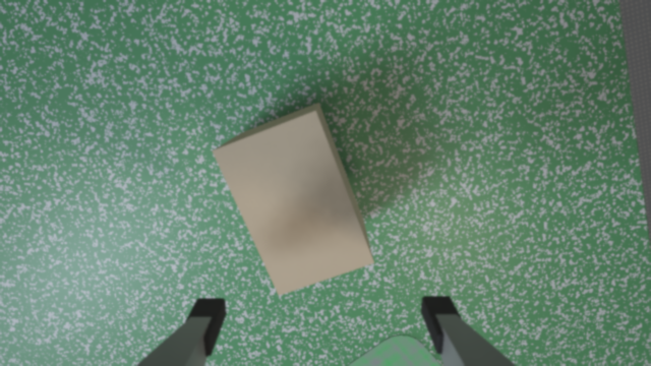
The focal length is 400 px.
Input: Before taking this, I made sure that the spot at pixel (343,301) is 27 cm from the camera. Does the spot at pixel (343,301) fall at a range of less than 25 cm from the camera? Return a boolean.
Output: false
